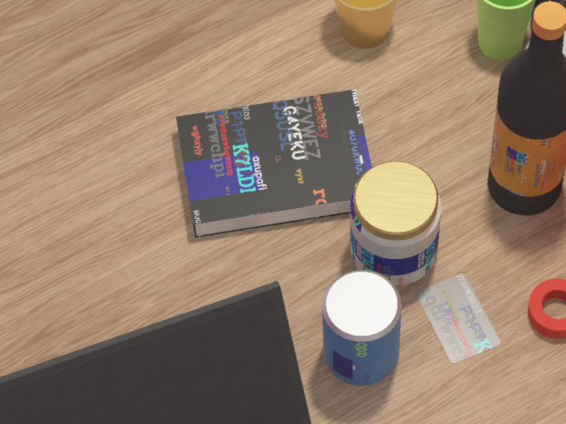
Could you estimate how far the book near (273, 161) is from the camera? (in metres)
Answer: Approx. 2 meters.
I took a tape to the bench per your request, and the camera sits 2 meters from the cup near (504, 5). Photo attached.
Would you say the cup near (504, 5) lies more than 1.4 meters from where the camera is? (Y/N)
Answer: Y.
